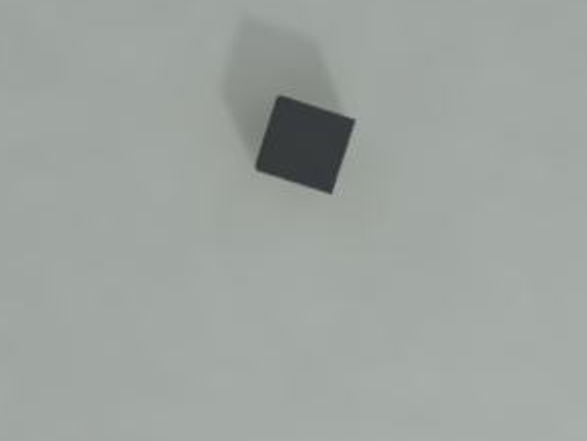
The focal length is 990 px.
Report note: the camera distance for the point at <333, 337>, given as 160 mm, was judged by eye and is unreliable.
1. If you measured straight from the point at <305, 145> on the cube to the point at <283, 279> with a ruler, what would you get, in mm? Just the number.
53
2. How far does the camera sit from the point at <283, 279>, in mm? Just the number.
337
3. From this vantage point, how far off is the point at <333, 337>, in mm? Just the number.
340
